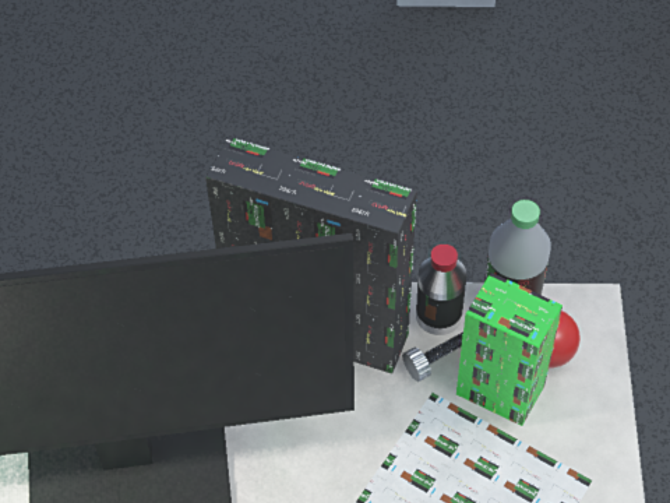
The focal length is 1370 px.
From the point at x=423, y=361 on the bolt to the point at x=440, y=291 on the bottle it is 0.08 metres.
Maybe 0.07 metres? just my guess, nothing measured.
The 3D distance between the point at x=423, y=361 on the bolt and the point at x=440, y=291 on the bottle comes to 0.08 metres.
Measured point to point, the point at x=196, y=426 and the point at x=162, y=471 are 0.1 metres apart.
